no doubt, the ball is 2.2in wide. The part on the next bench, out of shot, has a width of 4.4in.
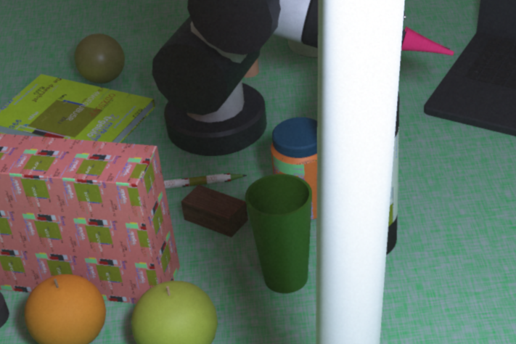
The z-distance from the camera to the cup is 31.6in.
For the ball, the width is 2.2in.
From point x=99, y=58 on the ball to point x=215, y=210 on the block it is 11.7in.
